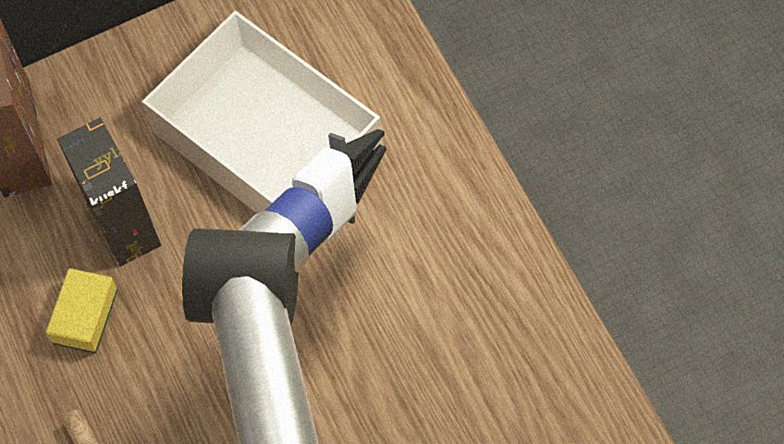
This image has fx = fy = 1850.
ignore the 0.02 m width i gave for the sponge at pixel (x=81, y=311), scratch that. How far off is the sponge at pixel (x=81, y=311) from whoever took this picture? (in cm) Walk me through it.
Real size ≈ 6.5 cm
Edges: (57, 302), (107, 319)
Size in the image = √((107 - 57)² + (319 - 302)²) = 53 px
Depth = focal length · real size / size in the image = 1850 · 6.5 / 53 = 226.9 cm
